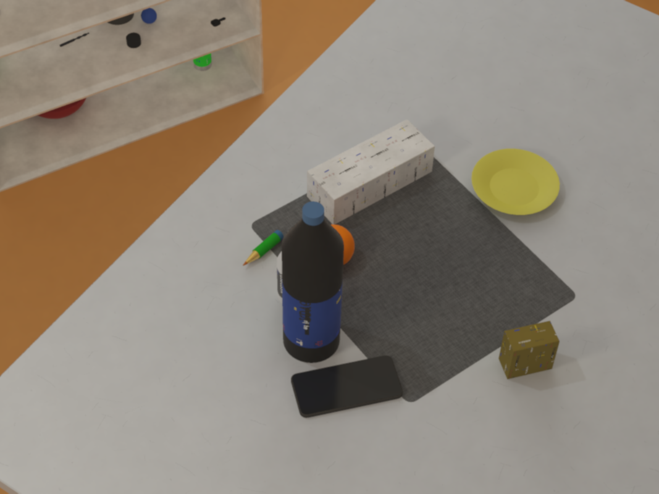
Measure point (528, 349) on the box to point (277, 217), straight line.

roughly 0.49 m

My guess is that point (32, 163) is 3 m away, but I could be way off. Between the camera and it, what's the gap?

I'd say 3.29 m.

